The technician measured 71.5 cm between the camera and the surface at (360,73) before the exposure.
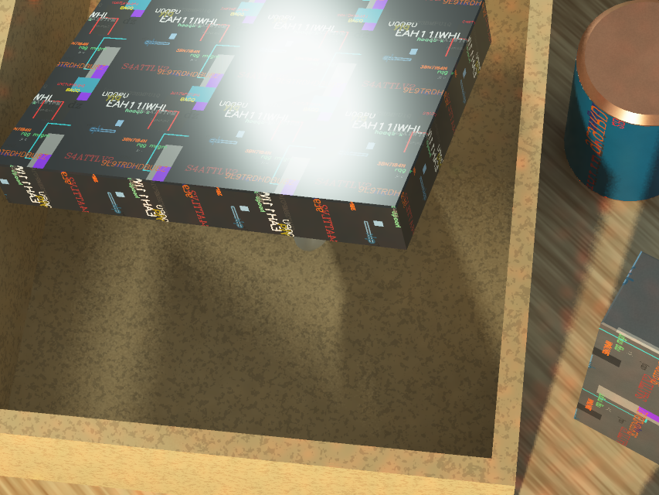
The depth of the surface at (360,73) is 71.5 cm.
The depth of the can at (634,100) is 73.5 cm.
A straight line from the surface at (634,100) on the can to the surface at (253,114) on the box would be 19.6 cm long.
